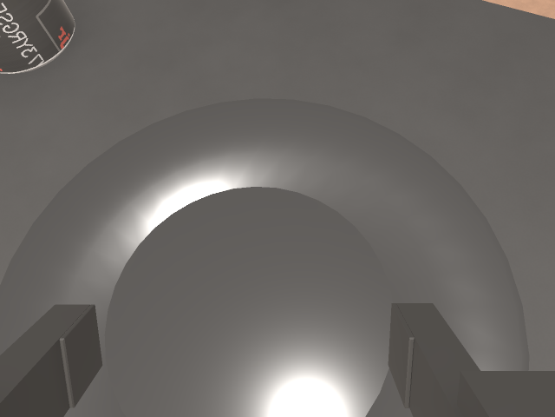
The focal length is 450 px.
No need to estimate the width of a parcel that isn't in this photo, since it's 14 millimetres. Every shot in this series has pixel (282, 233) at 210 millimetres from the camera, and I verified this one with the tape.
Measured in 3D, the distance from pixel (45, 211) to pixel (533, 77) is 263 millimetres.
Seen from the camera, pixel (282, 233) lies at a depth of 210 millimetres.
